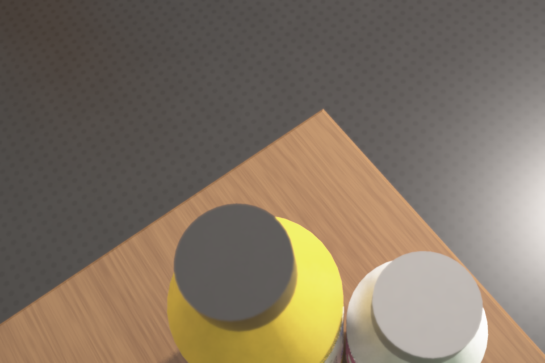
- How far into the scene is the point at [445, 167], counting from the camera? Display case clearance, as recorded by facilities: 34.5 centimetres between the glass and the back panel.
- ~106 centimetres
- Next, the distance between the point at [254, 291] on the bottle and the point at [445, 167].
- ~96.7 centimetres
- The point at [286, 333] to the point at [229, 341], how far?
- ~1.5 centimetres
